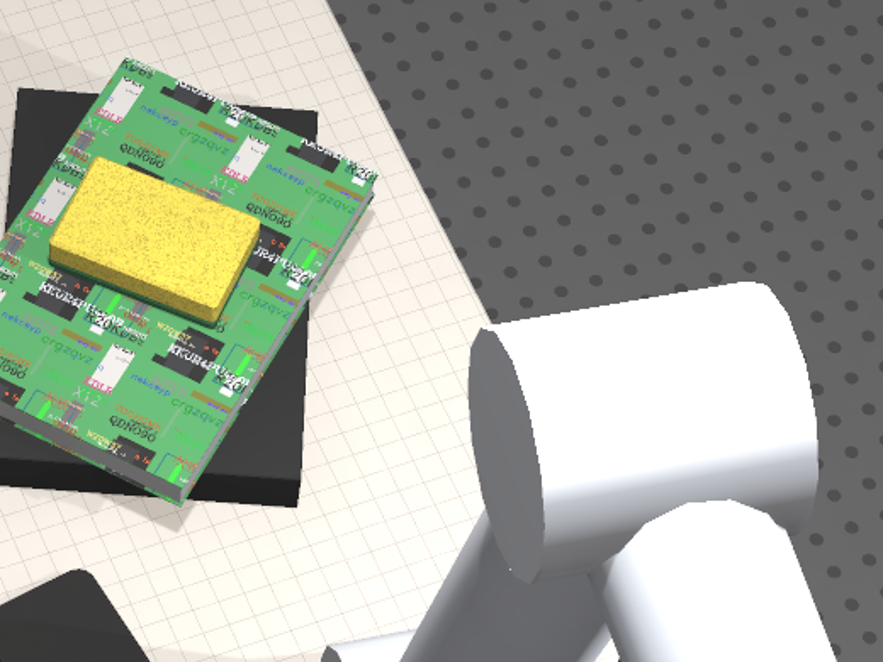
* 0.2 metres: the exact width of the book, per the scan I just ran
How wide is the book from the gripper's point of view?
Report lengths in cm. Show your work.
Real size ≈ 20.0 cm (your figure)
Answer: 20.0 cm
